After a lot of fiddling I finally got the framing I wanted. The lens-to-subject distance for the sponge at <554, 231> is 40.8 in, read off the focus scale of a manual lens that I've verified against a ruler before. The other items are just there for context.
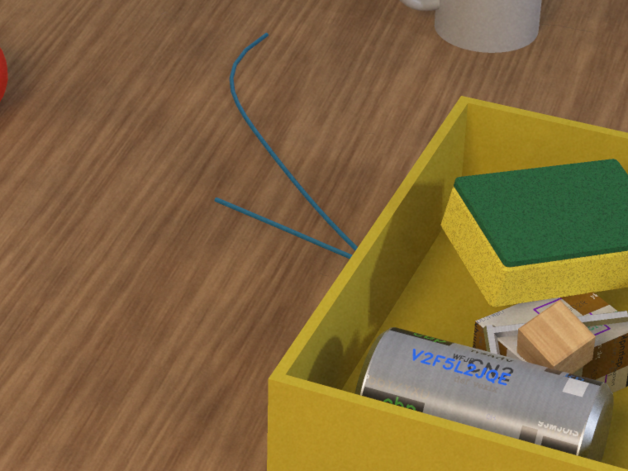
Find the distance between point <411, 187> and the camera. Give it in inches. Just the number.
42.8
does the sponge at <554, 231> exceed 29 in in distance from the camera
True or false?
True
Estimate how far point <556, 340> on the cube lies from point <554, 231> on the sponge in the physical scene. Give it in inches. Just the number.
3.1
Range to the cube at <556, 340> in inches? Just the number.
38.7
